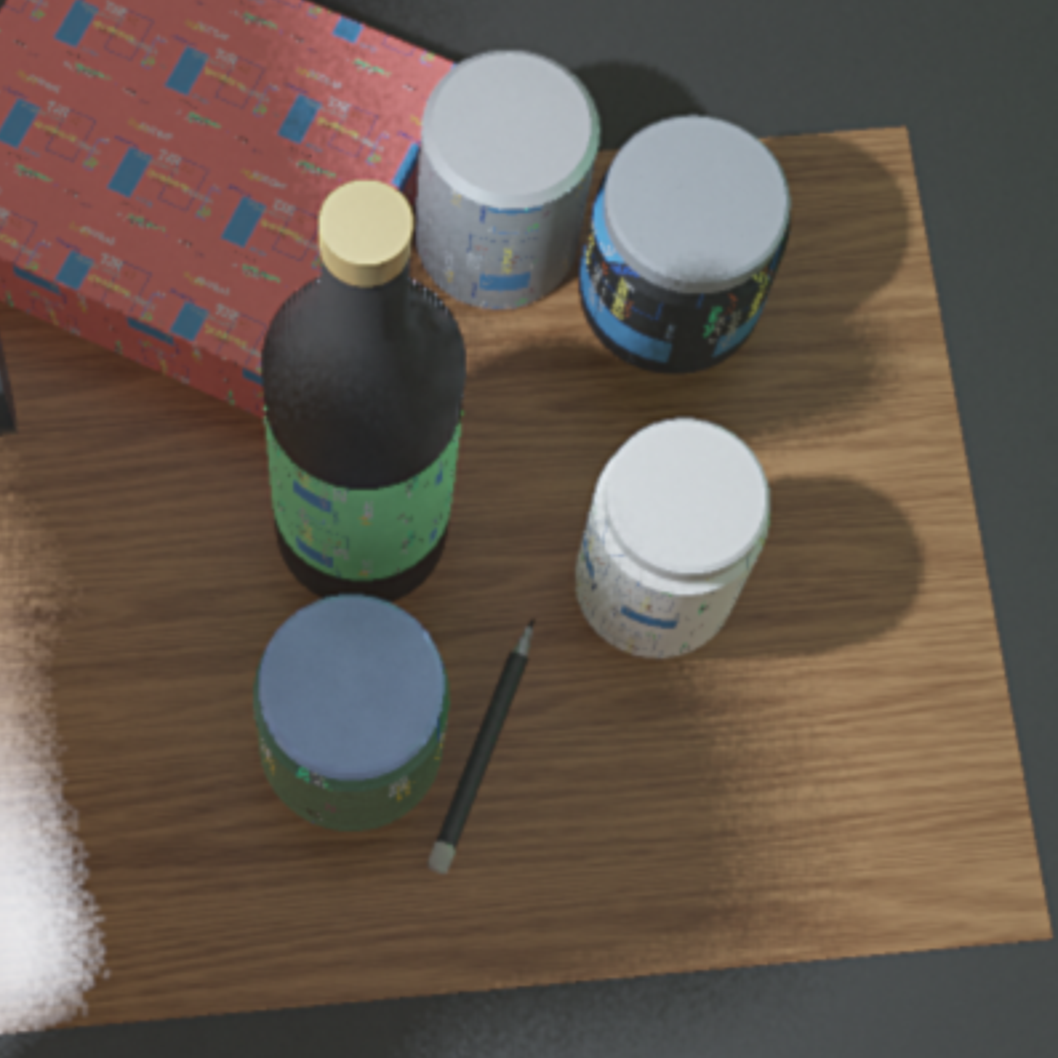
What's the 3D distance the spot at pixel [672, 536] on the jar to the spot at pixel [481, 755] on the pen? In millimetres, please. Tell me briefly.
Close to 143 millimetres.

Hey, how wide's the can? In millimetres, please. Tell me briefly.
Roughly 70 millimetres.

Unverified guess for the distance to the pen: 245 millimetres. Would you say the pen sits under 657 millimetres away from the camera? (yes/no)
no

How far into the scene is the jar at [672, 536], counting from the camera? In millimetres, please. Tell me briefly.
About 956 millimetres.

